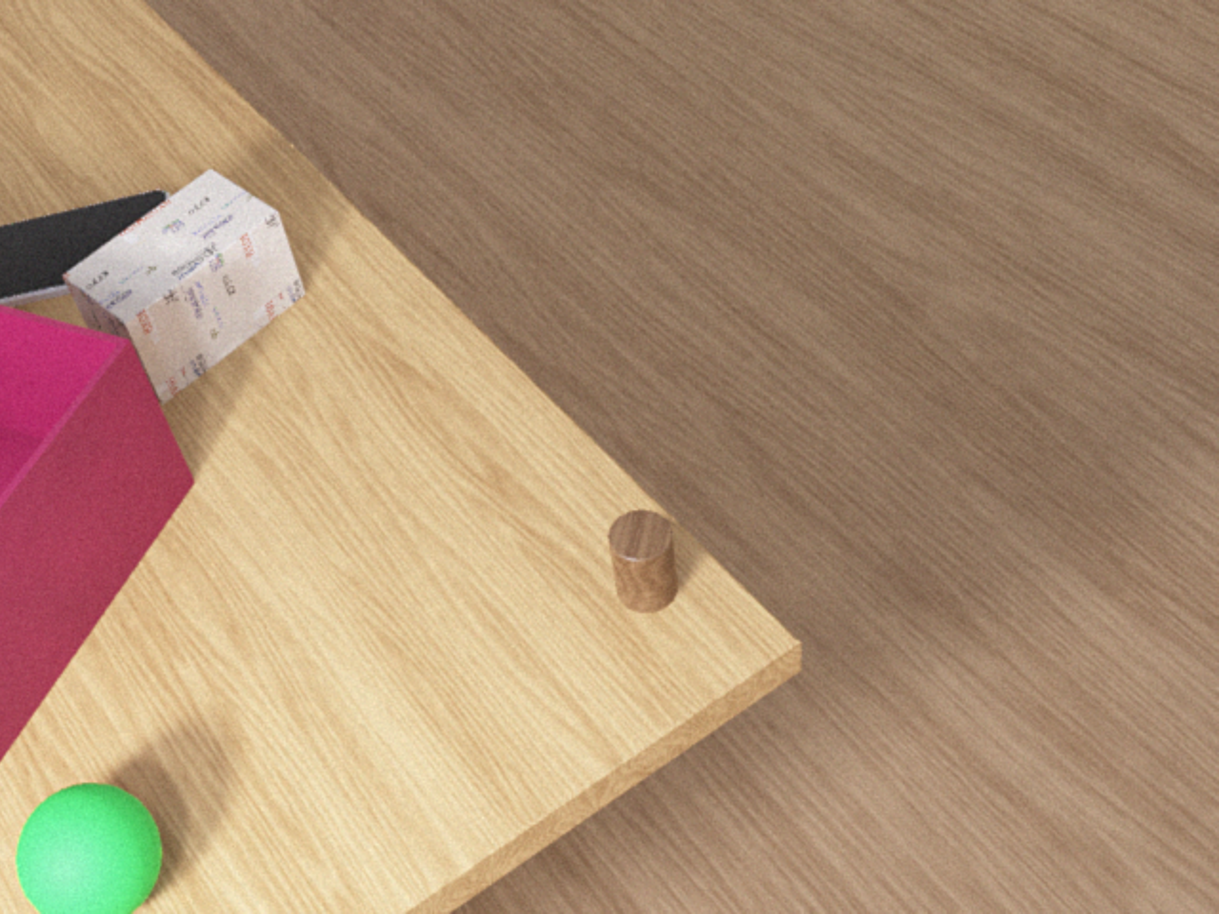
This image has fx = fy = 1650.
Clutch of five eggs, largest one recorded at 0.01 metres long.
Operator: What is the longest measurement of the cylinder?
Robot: 0.053 metres
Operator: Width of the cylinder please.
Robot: 0.03 metres
